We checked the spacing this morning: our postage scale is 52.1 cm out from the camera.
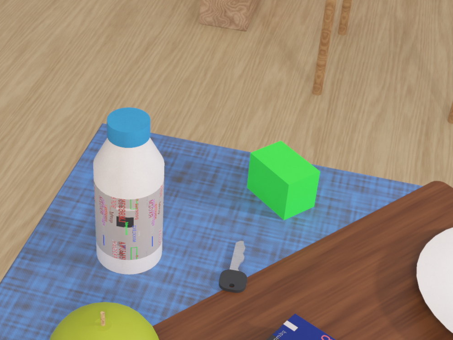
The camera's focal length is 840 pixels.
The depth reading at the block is 66.5 cm.
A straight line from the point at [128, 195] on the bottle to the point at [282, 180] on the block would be 14.4 cm long.
